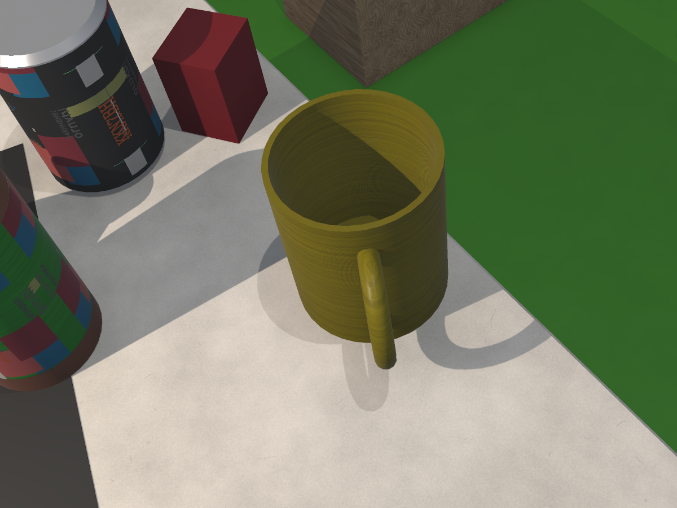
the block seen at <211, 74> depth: 46 cm
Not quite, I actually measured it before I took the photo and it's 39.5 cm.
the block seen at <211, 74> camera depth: 39.5 cm
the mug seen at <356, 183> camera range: 37.4 cm
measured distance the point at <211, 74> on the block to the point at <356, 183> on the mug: 9 cm
